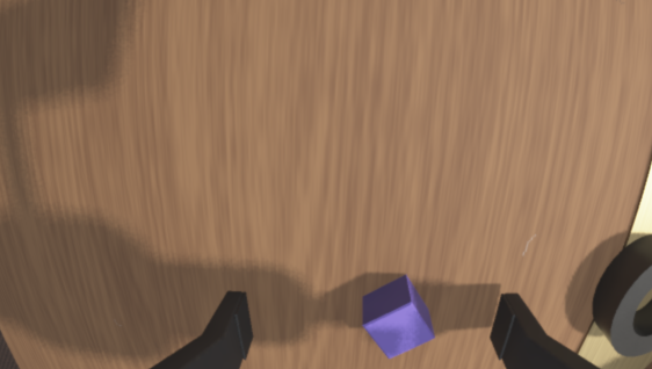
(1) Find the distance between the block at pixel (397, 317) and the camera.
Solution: 0.128 meters.
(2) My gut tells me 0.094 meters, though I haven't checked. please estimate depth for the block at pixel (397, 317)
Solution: 0.128 meters.
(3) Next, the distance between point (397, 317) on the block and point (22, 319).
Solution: 0.228 meters.
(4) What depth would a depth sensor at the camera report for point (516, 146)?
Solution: 0.126 meters.
